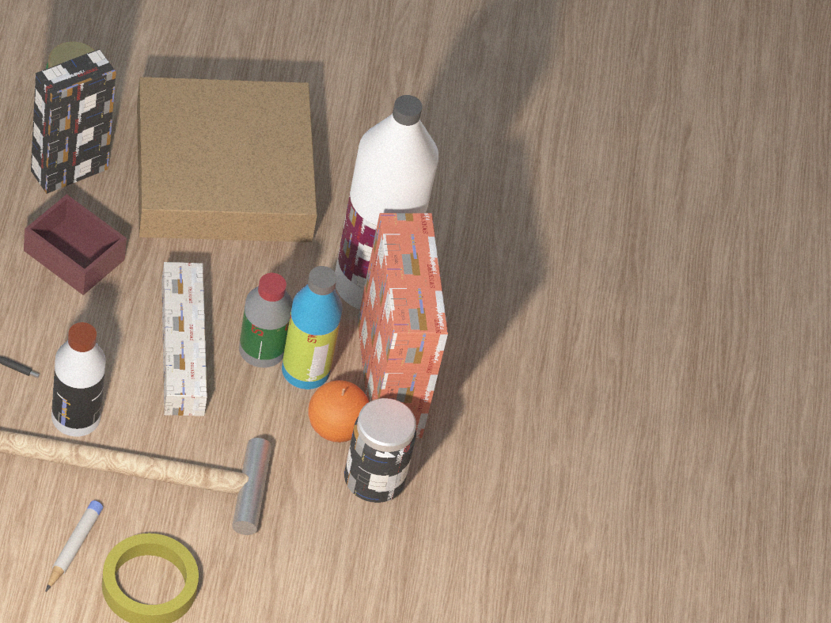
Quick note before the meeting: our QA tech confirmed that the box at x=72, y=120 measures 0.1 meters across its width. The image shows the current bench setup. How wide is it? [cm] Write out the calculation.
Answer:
Physical span ≈ 10.0 cm (from the question)
Answer: 10.0 cm
